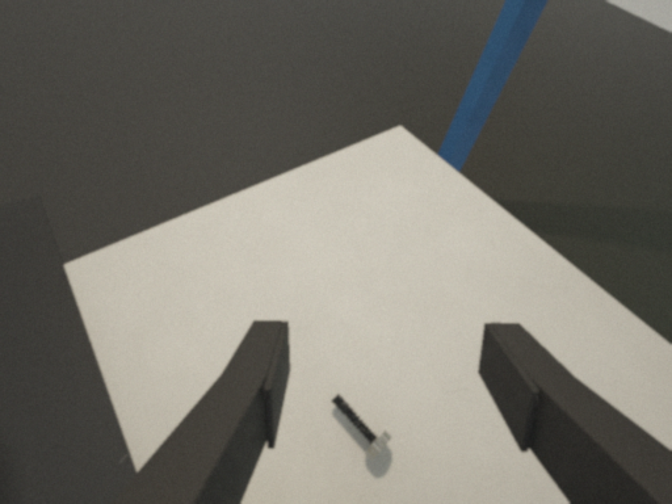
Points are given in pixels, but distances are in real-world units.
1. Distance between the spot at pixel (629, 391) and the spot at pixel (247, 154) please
Estimated: 1.61 m.
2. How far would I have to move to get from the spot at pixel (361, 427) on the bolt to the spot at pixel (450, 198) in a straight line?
Close to 0.19 m.
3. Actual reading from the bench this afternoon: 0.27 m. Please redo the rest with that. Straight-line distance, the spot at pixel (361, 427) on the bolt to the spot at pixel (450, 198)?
Based on your figure, 0.27 m.
